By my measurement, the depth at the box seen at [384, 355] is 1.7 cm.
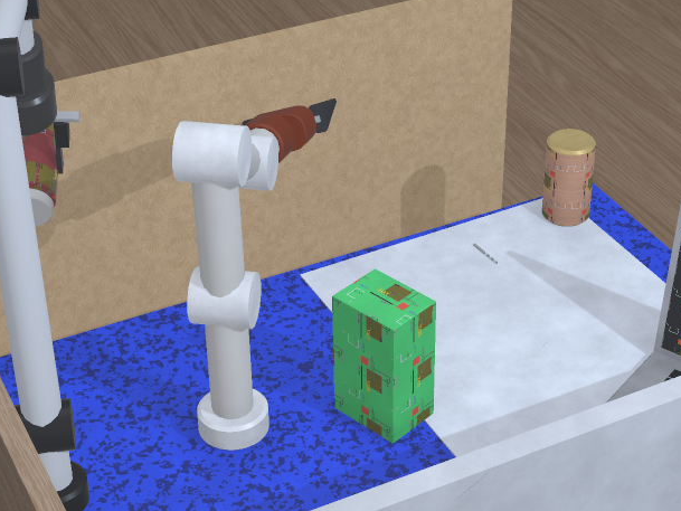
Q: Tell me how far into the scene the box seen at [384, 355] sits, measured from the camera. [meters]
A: 1.7 cm can't be right. It looks like about 1.7 meters.
